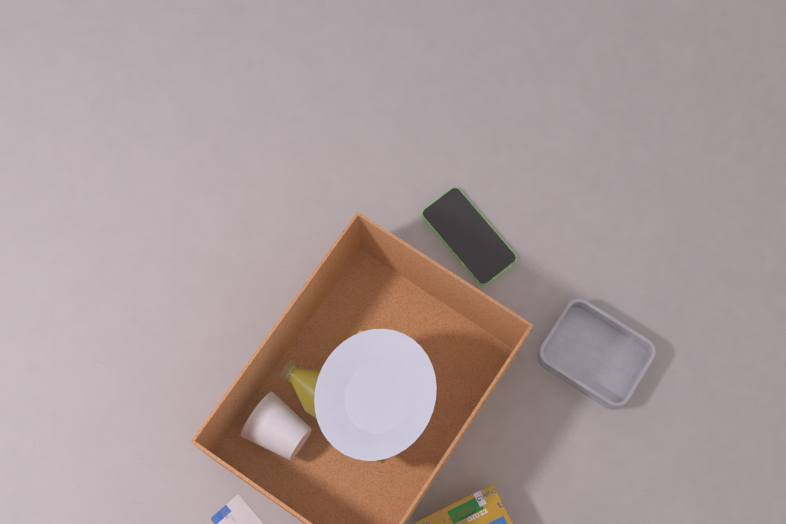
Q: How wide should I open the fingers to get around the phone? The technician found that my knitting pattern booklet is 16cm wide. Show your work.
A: Distance from the camera ≈ 180.2 cm
Edge pixels: (450, 251), (486, 221)
Apparent size = √((486 - 450)² + (251 - 221)²) = 47 px
Focal length ≈ 1140 px
True size = distance from the camera · apparent size / focal length = 180.2 · 47 / 1140 = 7.4 cm
